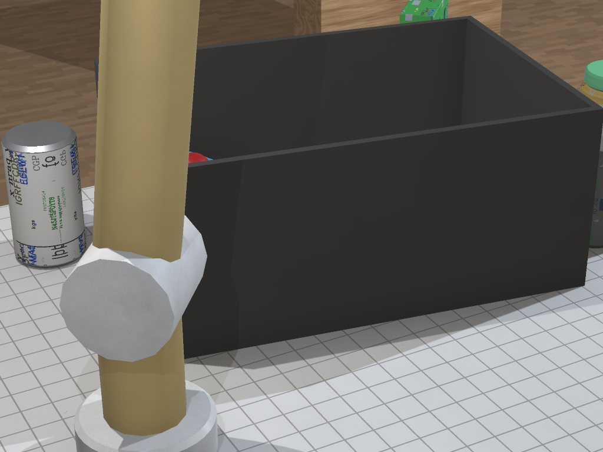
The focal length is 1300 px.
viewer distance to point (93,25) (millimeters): 3692
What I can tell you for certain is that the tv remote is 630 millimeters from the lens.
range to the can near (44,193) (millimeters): 1152
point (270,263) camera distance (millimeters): 1042
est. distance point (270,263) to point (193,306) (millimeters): 70
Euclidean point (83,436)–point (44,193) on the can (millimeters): 310
